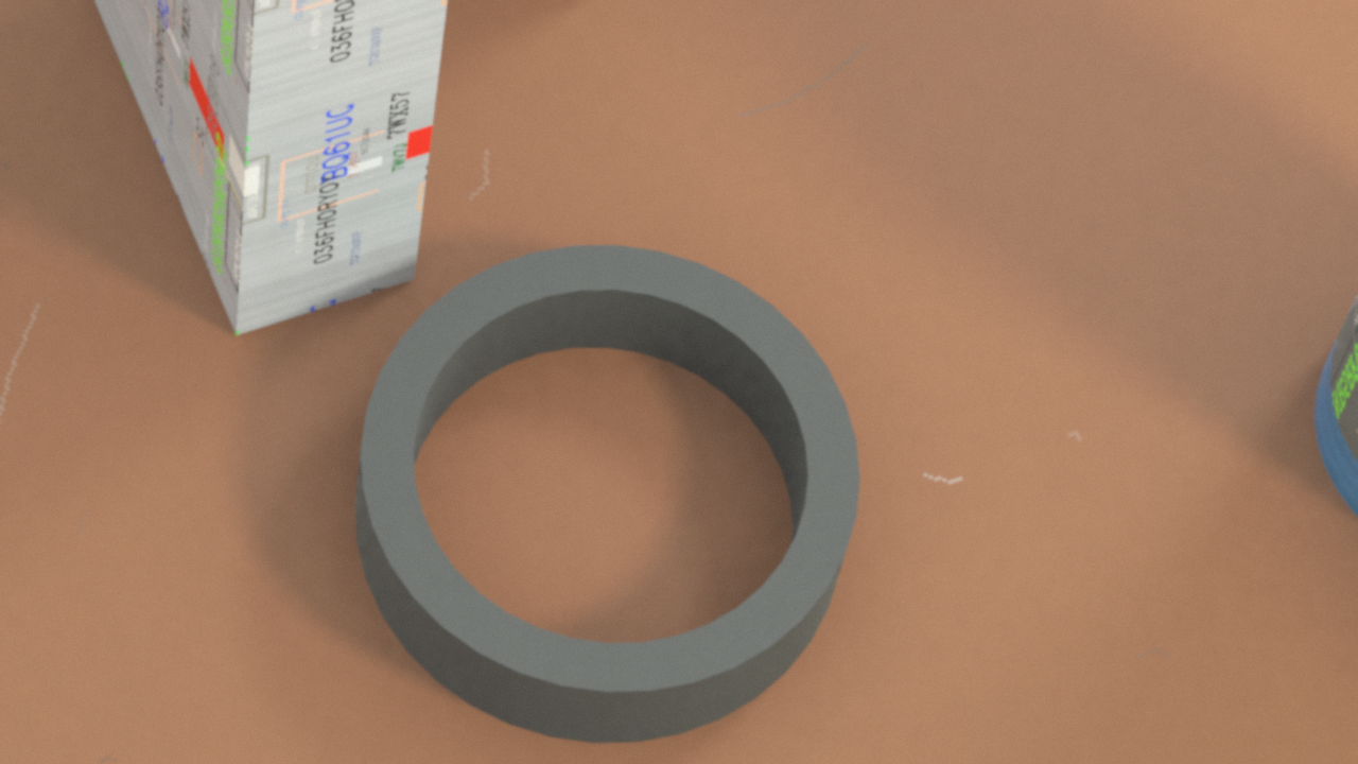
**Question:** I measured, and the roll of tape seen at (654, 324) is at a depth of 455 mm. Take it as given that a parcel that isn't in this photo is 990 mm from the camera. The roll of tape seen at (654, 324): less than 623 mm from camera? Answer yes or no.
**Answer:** Yes

